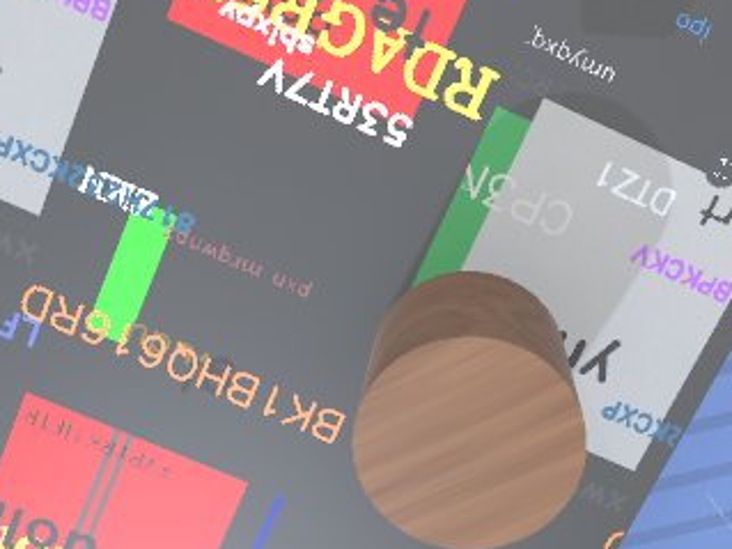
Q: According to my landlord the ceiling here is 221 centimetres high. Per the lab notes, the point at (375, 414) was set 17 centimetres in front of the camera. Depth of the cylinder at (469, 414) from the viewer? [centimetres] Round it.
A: 17 centimetres
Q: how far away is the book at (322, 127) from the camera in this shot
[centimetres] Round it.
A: 19 centimetres
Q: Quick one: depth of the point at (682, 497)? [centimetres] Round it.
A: 24 centimetres
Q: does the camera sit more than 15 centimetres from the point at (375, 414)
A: yep
